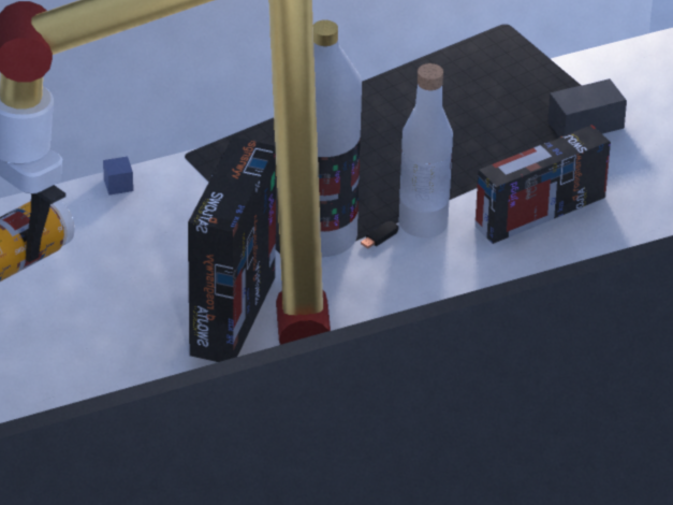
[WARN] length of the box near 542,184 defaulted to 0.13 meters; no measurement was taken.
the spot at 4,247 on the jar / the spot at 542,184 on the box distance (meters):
0.73
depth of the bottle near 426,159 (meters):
3.59
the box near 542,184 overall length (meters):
0.18
